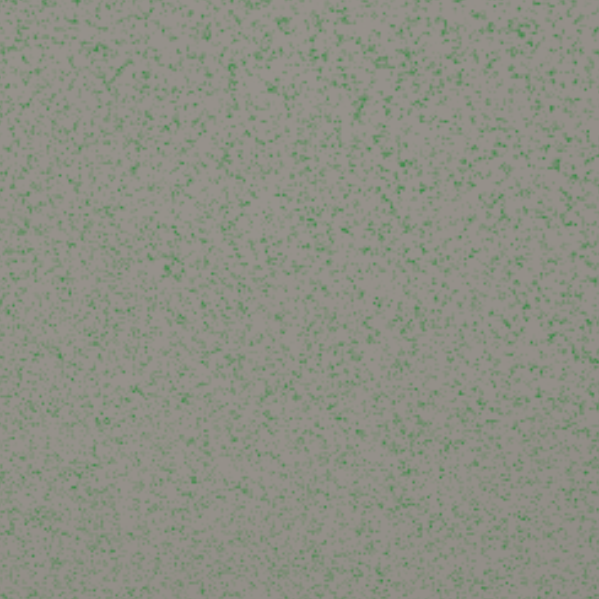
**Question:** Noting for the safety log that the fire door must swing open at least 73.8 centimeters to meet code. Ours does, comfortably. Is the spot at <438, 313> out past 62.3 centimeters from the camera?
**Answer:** No.

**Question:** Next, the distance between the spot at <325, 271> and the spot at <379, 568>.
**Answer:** 17 centimeters.

